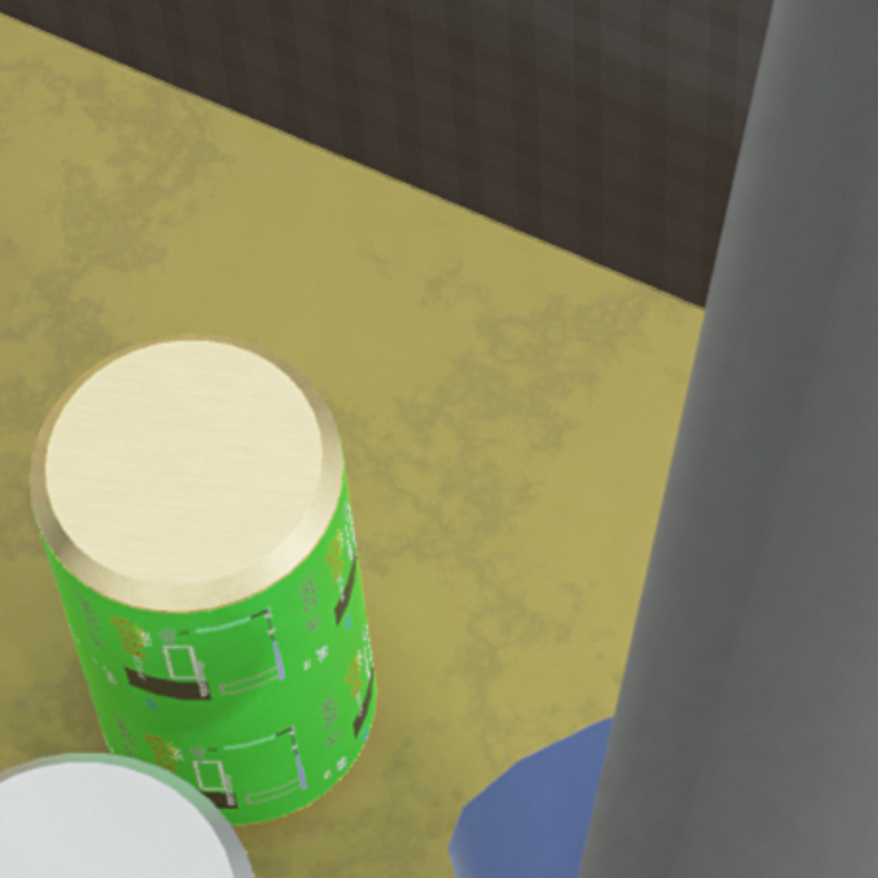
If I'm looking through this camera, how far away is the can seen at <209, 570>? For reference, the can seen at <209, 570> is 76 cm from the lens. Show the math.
Depth ≈ 76.0 cm (your figure)
No estimate is needed, so the answer is 76.0 cm.
